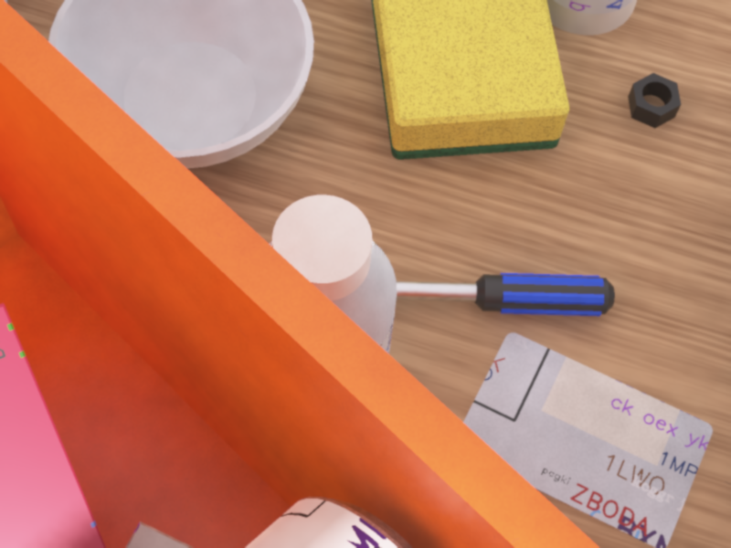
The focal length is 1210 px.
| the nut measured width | 2.1 cm |
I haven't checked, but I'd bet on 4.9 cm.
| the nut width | 2.1 cm |
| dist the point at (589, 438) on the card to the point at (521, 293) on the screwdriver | 6.1 cm |
